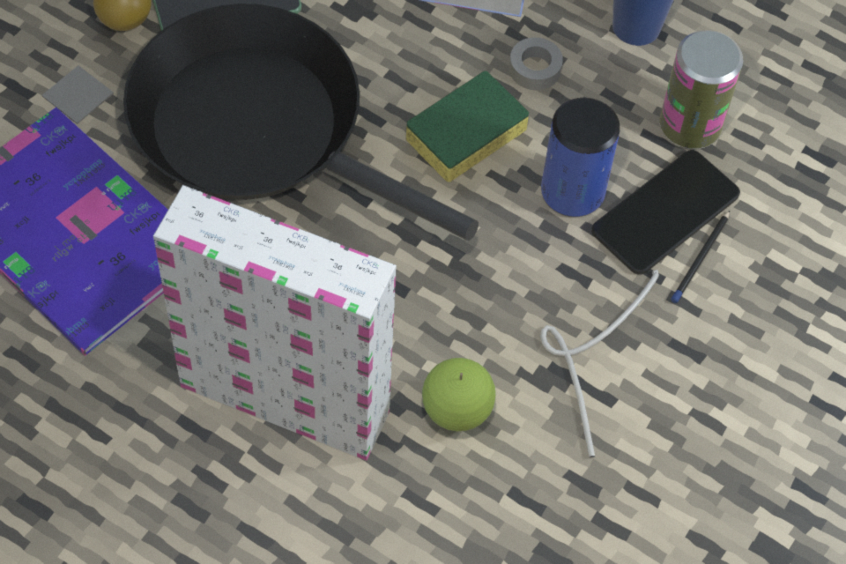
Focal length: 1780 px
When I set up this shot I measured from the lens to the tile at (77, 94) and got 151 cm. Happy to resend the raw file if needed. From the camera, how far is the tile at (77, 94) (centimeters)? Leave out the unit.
151
